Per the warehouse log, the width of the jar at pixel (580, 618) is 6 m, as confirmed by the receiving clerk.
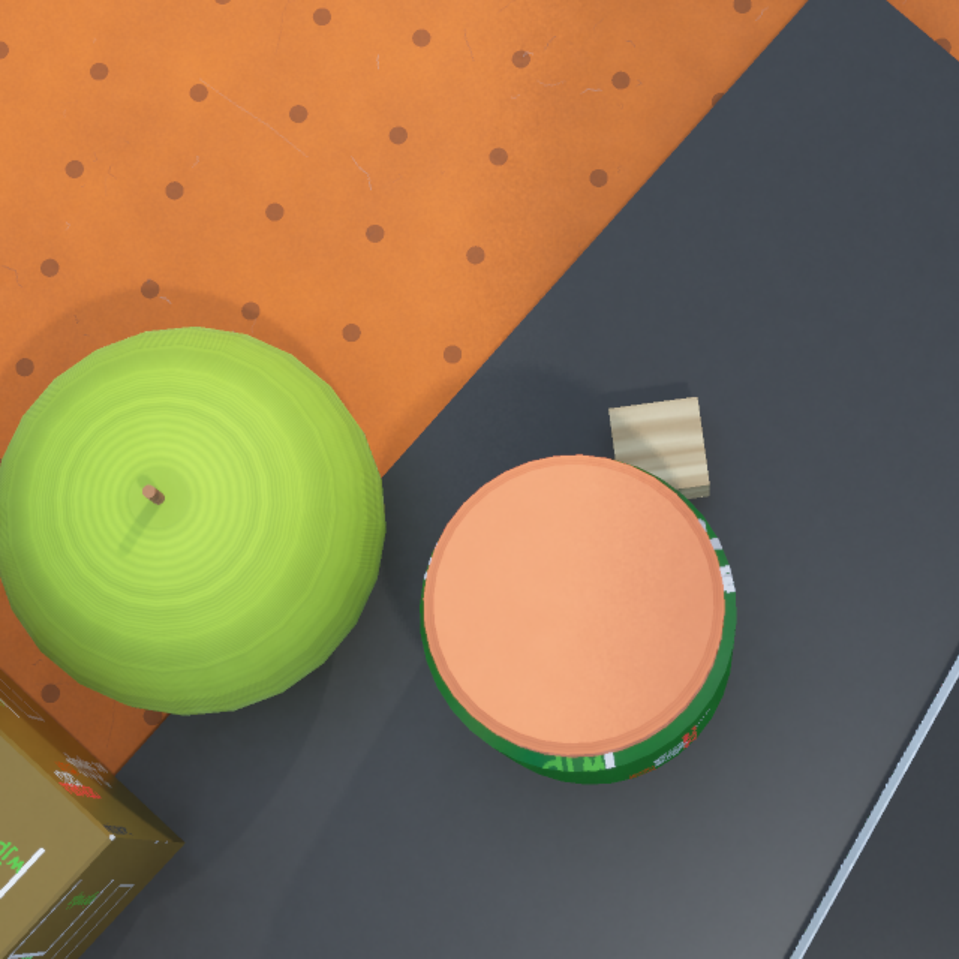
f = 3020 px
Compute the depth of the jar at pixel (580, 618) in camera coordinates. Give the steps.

6 m can't be right, so I'll go by the picture.
Actual span ≈ 6.0 cm
Edge pixels: (422, 599), (733, 638)
Span in the image = √((733 − 422)² + (638 − 599)²) = 313 px
Distance = focal length × actual span / span in the image = 3020 × 6.0 / 313 = 57.9 cm
